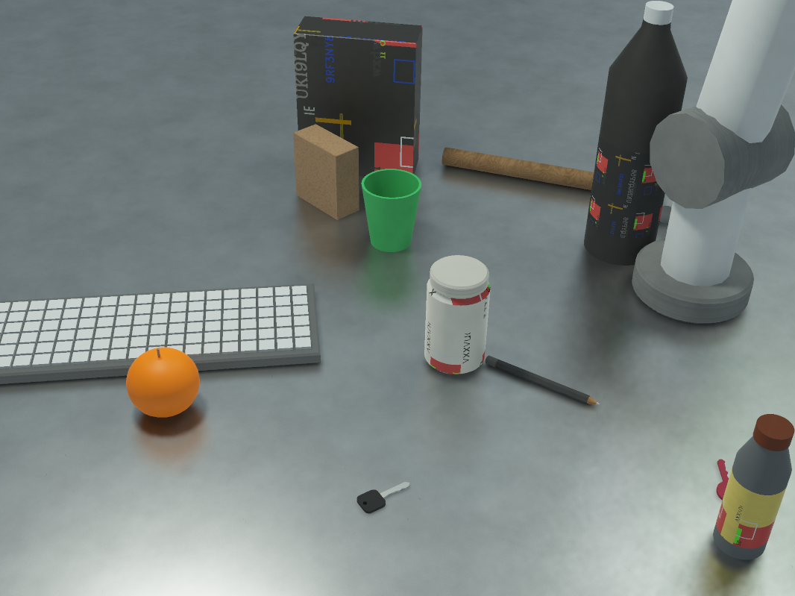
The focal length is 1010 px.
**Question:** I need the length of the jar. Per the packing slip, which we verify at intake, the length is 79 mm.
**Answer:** It's 79 mm long.

